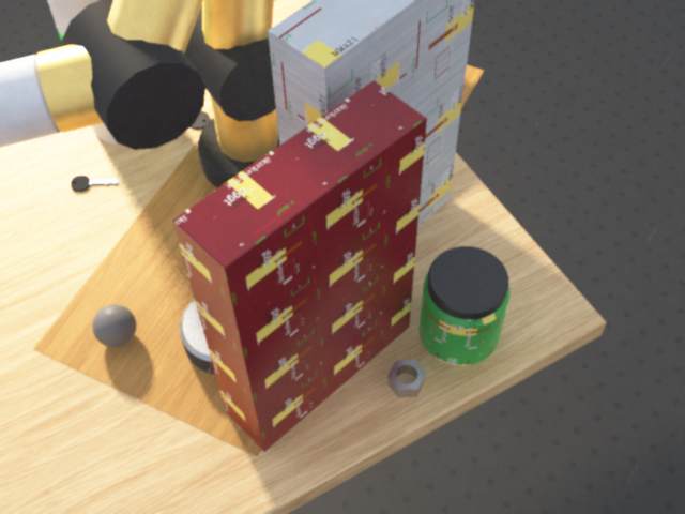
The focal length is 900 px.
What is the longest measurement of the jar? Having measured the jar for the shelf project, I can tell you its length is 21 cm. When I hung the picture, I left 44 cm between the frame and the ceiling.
Using the given value, 21 cm.
